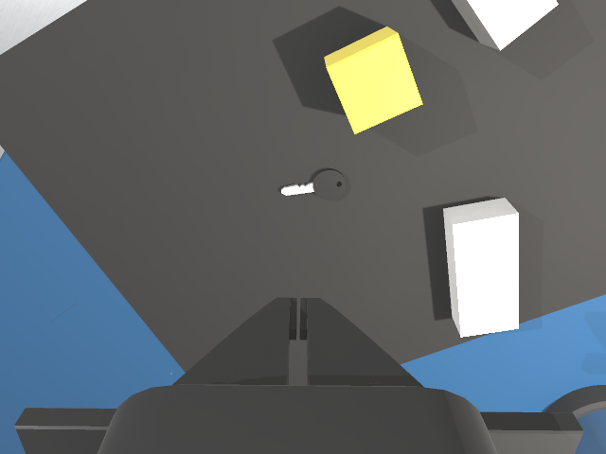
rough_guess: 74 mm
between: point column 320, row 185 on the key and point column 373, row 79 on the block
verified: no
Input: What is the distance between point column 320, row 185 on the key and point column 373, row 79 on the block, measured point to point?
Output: 93 mm
